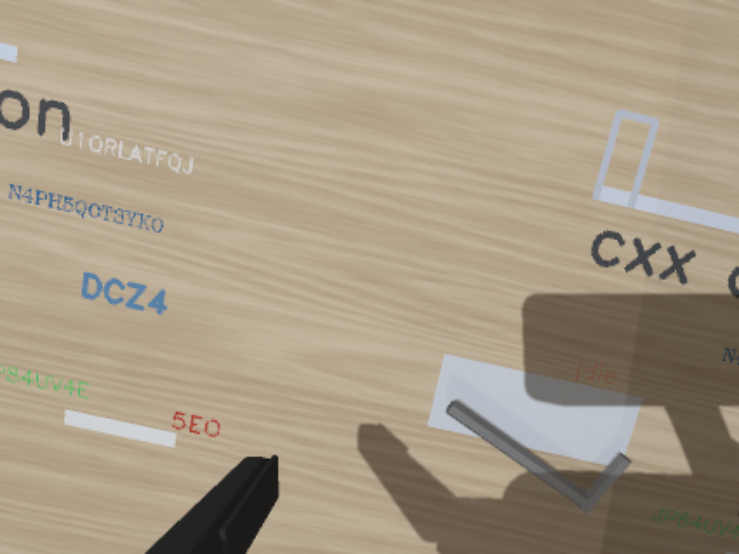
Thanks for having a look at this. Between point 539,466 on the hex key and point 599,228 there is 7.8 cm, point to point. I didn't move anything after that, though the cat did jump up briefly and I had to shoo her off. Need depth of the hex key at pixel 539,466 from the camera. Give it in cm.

16.1 cm.

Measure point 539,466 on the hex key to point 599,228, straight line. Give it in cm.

7.8 cm.

